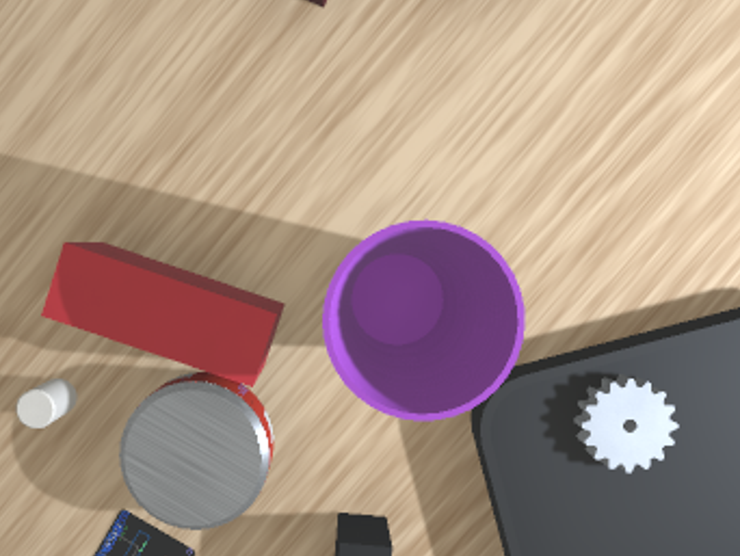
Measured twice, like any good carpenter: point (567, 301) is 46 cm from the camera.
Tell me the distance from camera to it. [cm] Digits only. 46
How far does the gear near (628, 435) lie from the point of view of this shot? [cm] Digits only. 44.8
